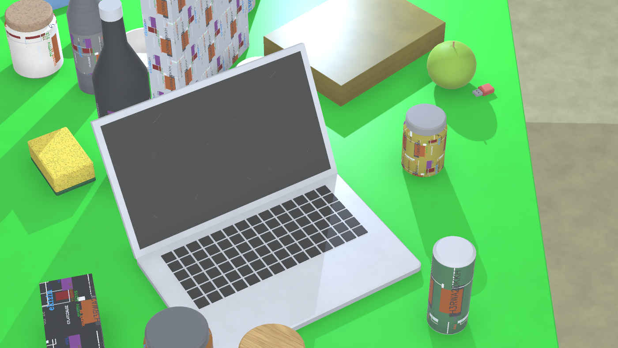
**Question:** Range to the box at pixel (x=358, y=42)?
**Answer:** 1.94 meters

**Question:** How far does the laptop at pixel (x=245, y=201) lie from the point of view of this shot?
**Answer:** 1.7 meters

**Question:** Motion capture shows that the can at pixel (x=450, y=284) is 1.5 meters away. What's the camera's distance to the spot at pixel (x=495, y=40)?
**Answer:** 2.03 meters

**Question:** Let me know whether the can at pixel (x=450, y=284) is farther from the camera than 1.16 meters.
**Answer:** yes

